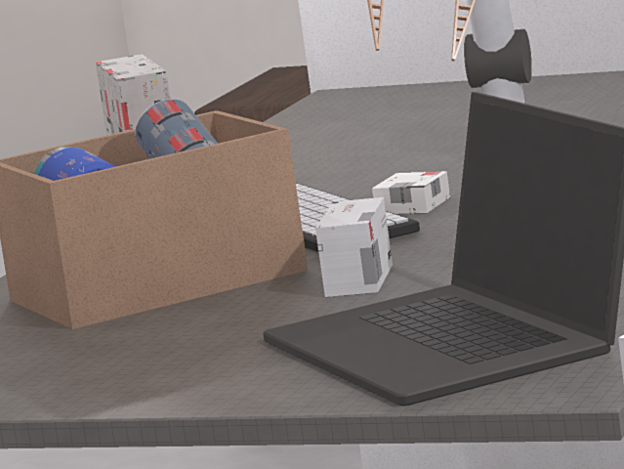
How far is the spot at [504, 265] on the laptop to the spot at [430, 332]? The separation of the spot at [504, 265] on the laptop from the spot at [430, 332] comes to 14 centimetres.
14 centimetres
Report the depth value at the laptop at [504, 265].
339 centimetres
